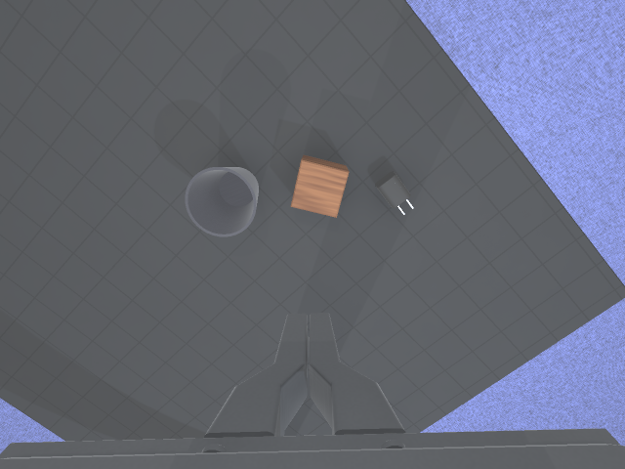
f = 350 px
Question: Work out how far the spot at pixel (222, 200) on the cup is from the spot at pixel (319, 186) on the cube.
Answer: 5.3in

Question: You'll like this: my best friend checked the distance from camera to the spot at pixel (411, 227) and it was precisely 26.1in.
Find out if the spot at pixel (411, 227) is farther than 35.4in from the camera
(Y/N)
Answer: N

